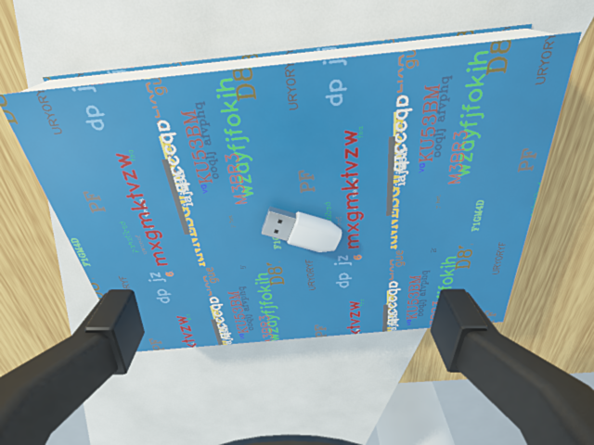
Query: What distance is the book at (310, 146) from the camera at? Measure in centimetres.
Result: 14.9 centimeters
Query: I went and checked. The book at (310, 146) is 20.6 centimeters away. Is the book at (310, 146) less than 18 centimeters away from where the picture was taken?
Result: No
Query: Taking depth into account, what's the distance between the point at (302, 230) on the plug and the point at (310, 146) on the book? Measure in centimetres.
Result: 4.8 centimeters
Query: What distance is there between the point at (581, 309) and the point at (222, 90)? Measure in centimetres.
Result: 35.9 centimeters
